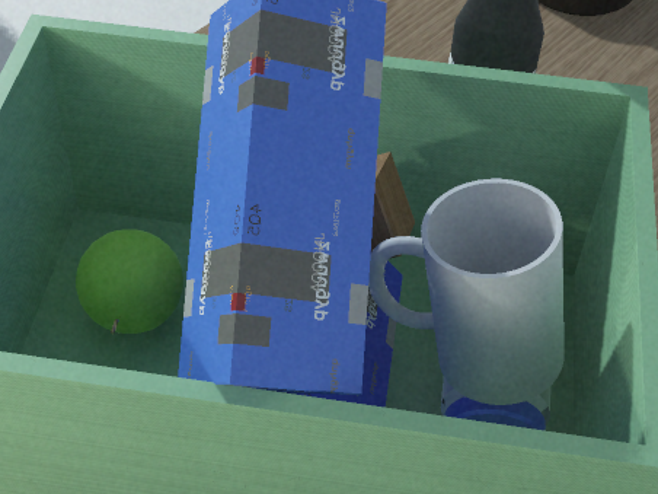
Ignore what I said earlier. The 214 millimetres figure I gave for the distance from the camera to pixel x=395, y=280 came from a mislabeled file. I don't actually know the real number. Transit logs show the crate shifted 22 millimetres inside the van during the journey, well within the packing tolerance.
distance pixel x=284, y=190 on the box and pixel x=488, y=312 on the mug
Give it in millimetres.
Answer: 132
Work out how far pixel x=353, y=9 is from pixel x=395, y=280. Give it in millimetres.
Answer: 218
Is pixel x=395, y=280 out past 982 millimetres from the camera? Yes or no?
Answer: no
